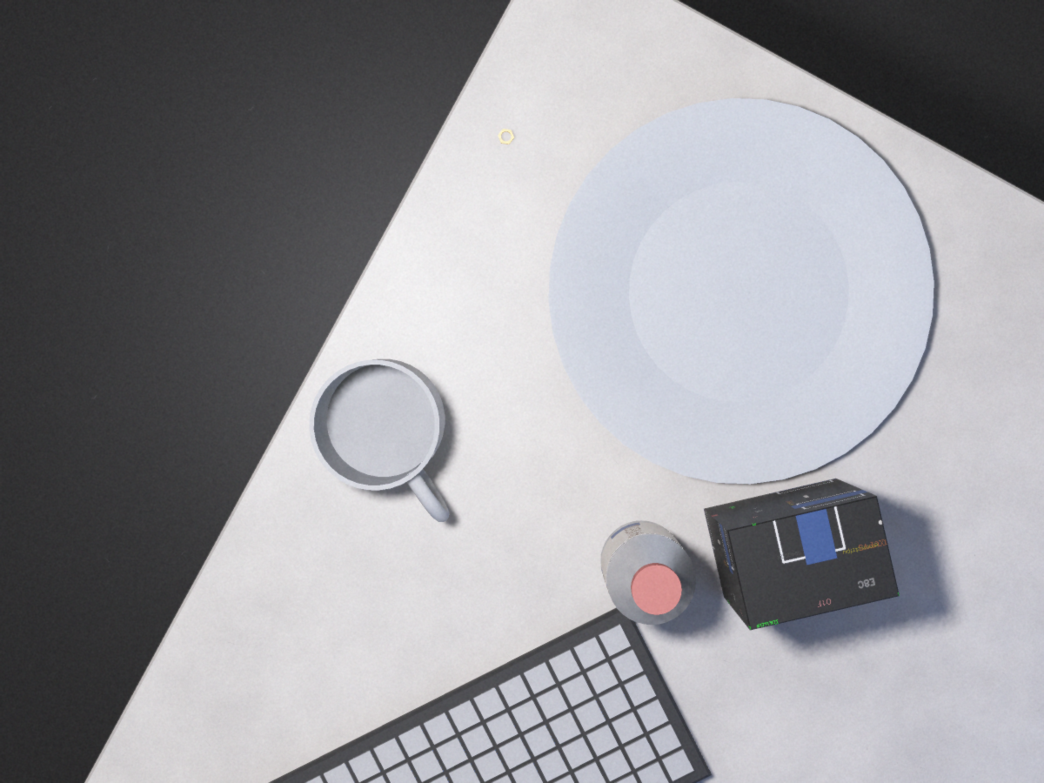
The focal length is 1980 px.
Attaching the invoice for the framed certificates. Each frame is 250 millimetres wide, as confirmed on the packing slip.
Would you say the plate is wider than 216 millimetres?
yes

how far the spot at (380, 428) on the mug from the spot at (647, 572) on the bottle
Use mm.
The segment joining the spot at (380, 428) on the mug and the spot at (647, 572) on the bottle has a length of 245 millimetres.

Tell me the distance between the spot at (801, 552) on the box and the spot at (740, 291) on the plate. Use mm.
From the spot at (801, 552) on the box to the spot at (740, 291) on the plate it is 225 millimetres.

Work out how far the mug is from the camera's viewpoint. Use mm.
The range from the camera to the mug is 1351 millimetres.

